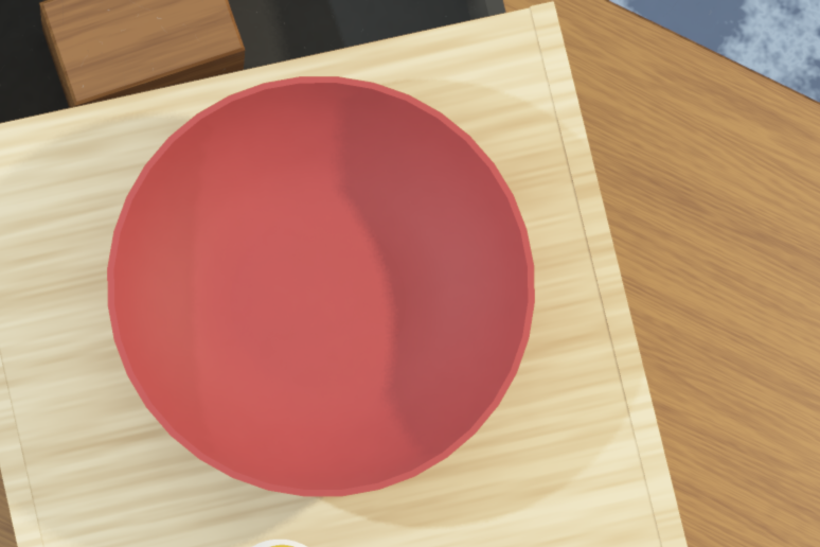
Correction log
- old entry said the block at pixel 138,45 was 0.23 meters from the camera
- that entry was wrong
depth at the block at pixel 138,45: 2.04 meters
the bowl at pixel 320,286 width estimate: 0.19 meters
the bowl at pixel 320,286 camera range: 1.97 meters
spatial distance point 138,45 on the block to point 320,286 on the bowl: 0.15 meters
